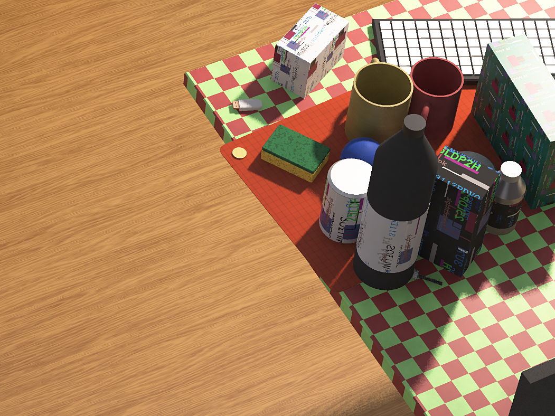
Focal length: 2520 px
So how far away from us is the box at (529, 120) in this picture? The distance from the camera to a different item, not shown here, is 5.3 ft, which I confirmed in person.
11.9 ft

